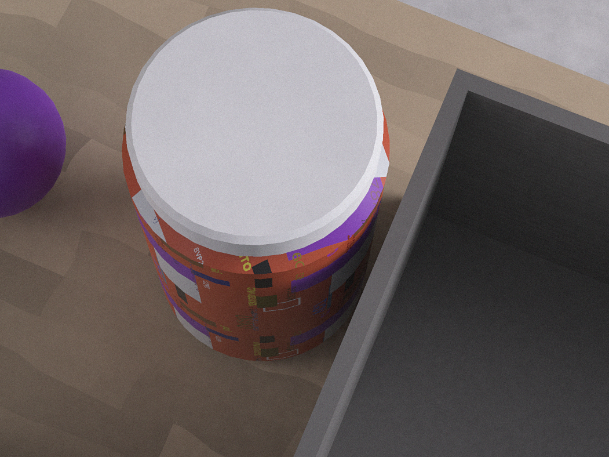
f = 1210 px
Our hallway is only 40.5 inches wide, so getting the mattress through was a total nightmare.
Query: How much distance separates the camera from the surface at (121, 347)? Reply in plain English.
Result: The camera is 19 inches from the surface at (121, 347).
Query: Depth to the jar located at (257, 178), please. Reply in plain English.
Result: Roughly 13.9 inches from the viewpoint.
